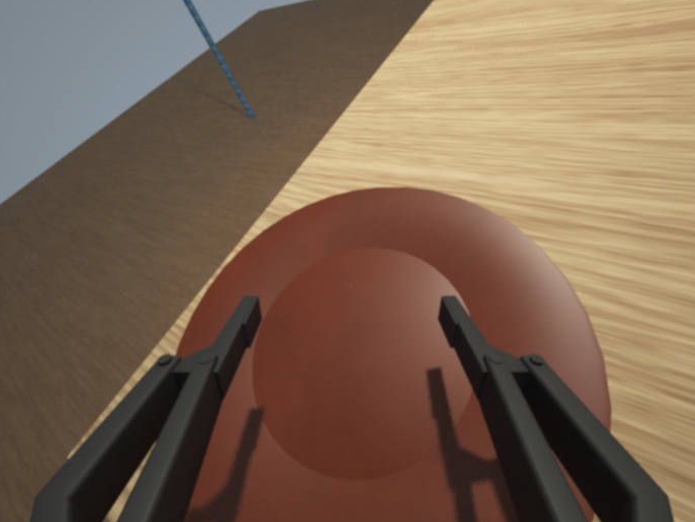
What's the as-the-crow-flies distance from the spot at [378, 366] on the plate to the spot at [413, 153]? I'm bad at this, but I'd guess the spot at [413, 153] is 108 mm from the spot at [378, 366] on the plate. roughly 212 mm
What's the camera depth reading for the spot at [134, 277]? roughly 1725 mm
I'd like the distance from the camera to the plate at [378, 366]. roughly 183 mm
